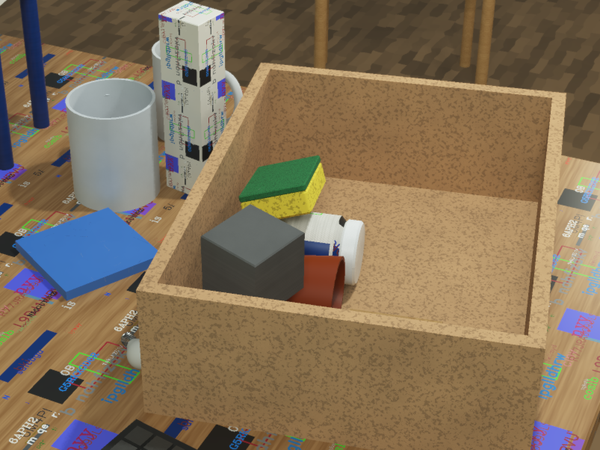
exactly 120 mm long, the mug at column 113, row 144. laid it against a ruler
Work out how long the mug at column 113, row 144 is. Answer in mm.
120
